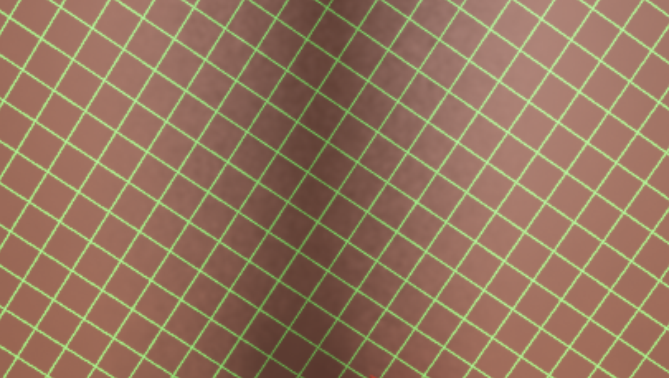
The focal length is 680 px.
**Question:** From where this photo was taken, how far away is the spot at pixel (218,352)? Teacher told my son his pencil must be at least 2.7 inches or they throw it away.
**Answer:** 8.2 inches.

